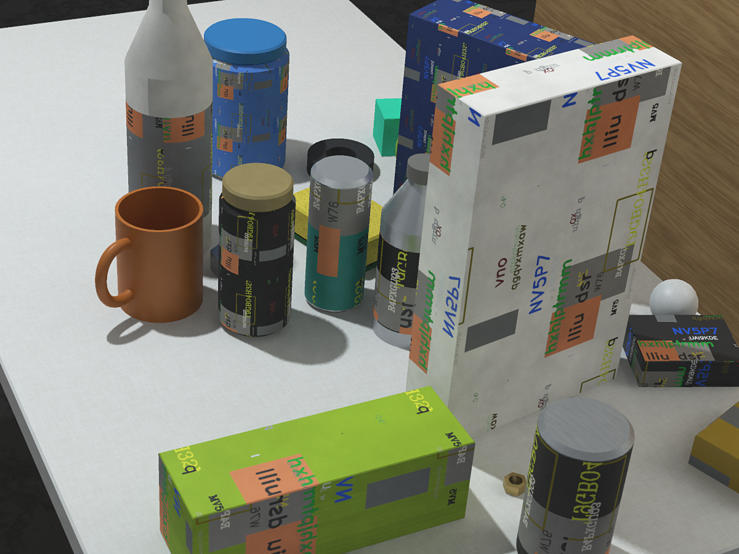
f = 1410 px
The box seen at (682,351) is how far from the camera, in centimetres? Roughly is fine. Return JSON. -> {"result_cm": 119}
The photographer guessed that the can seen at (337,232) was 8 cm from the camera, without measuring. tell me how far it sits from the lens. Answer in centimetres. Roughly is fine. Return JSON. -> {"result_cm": 120}
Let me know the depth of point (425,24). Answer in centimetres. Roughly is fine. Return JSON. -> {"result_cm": 125}
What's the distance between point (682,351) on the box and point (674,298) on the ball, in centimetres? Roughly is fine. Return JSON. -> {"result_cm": 7}
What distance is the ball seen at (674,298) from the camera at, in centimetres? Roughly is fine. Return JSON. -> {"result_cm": 124}
